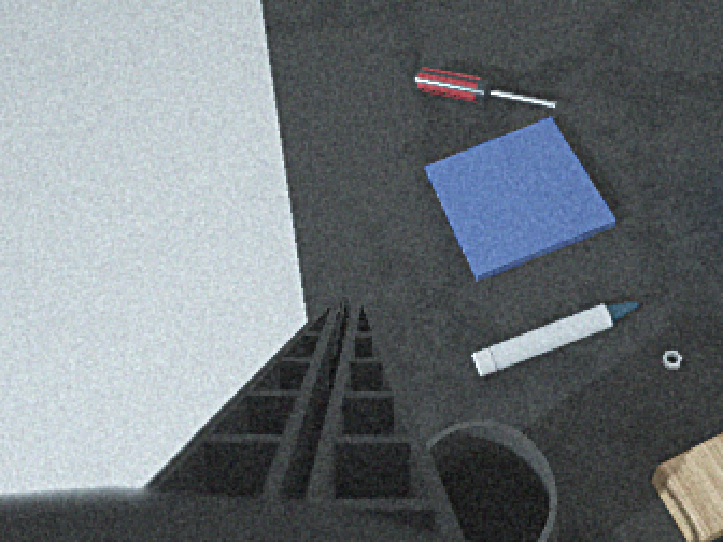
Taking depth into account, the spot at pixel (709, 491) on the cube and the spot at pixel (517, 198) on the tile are 22.4 cm apart.
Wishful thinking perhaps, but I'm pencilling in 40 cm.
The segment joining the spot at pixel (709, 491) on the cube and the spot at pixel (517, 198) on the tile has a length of 22.4 cm.
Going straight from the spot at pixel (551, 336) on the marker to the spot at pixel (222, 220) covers 132.6 cm.
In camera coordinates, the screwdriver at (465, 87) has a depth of 54.8 cm.
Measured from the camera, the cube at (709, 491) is 35.6 cm away.
